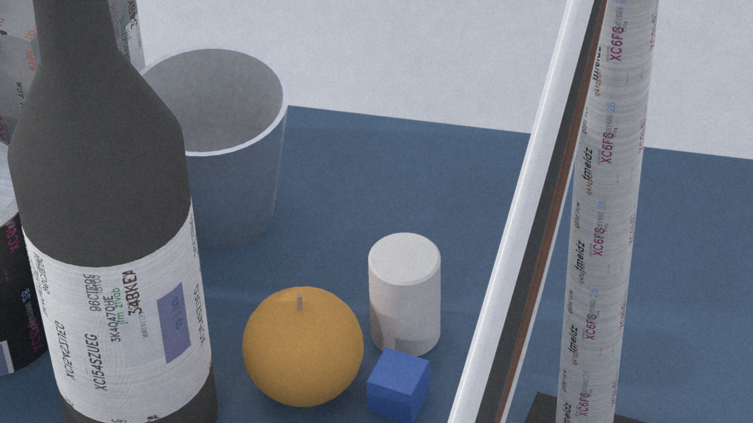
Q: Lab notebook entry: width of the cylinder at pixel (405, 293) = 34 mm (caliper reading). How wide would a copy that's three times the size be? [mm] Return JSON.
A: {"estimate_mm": 102}
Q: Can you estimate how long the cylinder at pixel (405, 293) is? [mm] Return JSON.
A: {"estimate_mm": 60}
